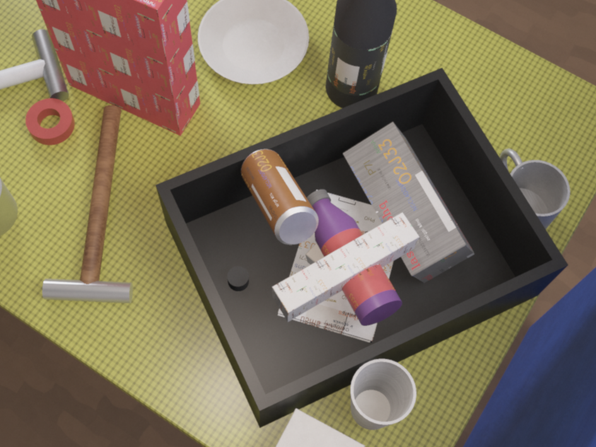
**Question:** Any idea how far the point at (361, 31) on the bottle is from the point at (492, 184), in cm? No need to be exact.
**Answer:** 25

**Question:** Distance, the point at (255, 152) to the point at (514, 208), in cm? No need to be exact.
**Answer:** 33

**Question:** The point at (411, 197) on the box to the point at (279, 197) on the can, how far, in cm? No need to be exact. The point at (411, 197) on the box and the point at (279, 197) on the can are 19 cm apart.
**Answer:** 19

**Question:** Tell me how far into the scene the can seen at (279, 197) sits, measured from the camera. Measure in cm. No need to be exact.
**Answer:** 95

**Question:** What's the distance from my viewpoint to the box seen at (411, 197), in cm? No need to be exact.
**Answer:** 105

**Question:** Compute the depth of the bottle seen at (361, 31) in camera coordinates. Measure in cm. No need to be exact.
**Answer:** 102

